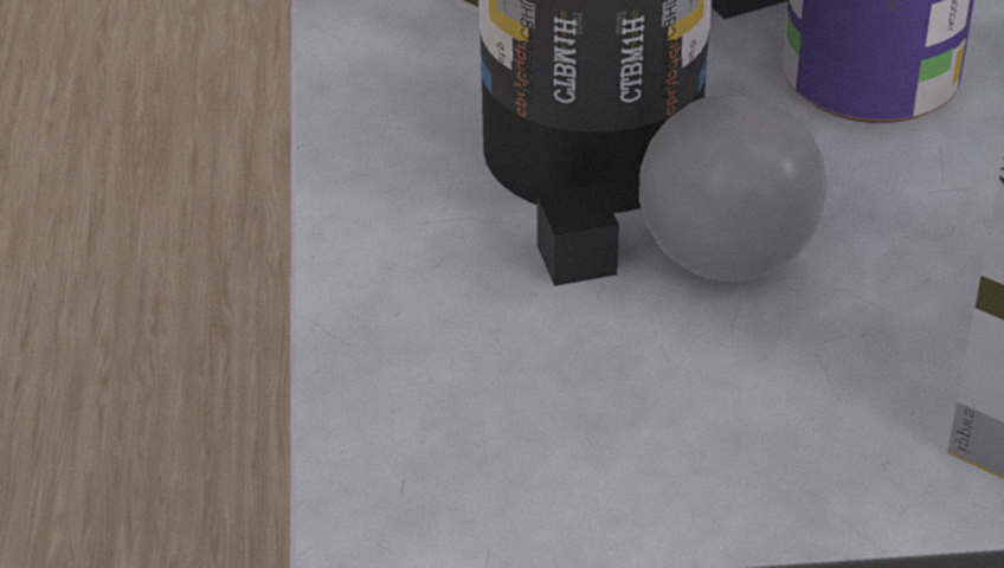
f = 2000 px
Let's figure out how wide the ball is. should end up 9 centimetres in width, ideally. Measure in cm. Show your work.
Distance from the camera ≈ 71.5 cm
Opposite edges: (639, 187), (826, 187)
Size in pixels = 826 - 639 = 187 px
Actual size = distance from the camera * size in pixels / focal length = 71.5 * 187 / 2000 = 6.7 cm
